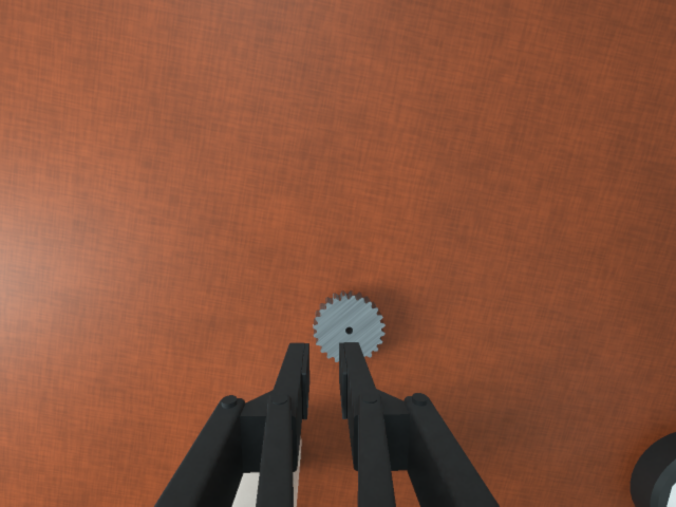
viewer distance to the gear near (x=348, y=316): 9.3 in
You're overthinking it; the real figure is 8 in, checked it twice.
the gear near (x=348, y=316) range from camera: 8 in
